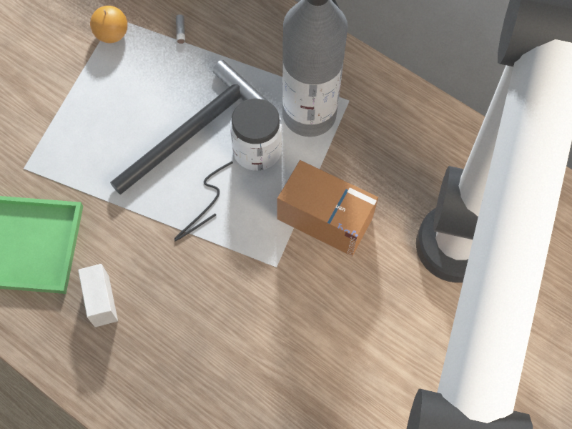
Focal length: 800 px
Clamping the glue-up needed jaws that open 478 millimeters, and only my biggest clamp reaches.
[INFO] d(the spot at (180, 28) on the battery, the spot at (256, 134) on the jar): 295 millimeters
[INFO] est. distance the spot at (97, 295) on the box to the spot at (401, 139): 532 millimeters
